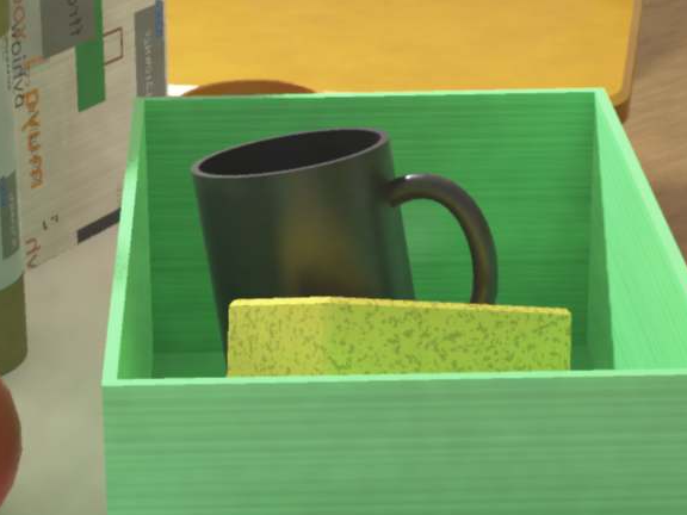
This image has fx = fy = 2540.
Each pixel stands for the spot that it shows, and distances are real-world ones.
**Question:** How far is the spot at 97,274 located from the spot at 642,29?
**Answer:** approx. 263.6 centimeters

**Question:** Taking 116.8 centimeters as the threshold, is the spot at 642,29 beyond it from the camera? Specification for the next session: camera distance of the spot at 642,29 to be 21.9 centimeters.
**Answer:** yes

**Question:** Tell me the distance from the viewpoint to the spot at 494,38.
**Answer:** approx. 210 centimeters

